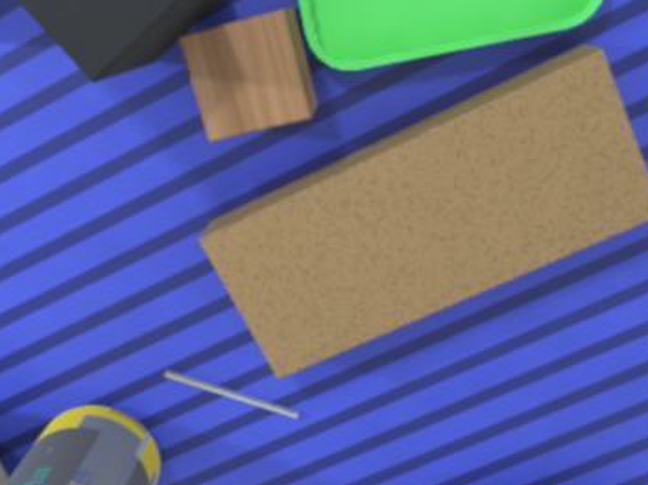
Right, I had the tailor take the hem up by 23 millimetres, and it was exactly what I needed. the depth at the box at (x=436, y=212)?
Maybe 286 millimetres.
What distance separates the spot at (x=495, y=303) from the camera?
Estimated at 323 millimetres.
